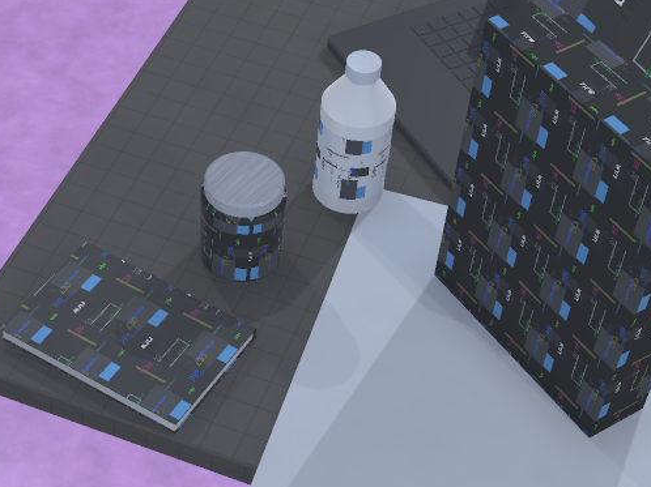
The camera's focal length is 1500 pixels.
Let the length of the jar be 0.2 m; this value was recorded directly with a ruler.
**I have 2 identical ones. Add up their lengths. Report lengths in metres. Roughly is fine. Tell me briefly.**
Going by the figure you gave, it's 0.4 m.

